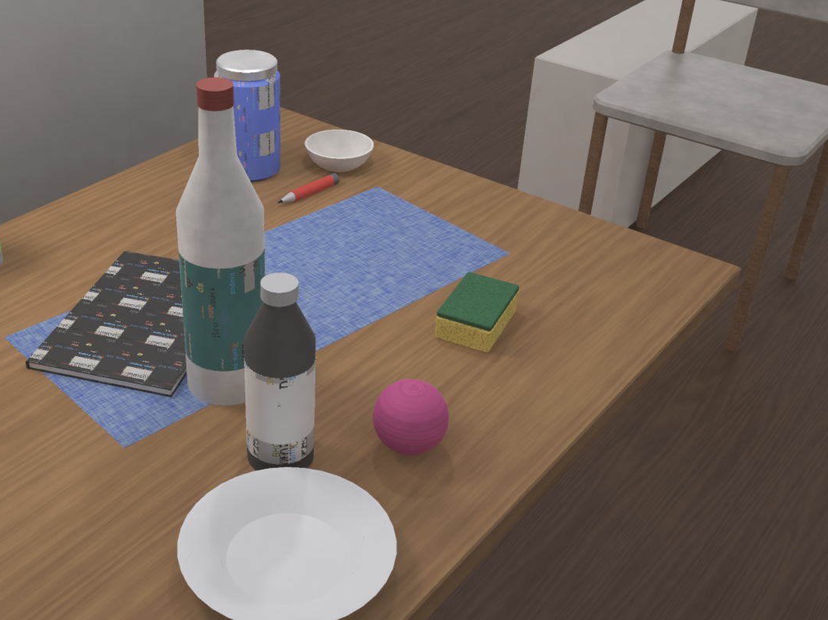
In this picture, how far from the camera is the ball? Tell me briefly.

That's 887 mm.

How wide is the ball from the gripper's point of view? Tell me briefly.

My estimate is 65 mm.

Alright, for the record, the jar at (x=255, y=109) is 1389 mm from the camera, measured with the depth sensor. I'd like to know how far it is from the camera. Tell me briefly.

The answer is 1389 mm.

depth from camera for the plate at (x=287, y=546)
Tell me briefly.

882 mm from the camera.

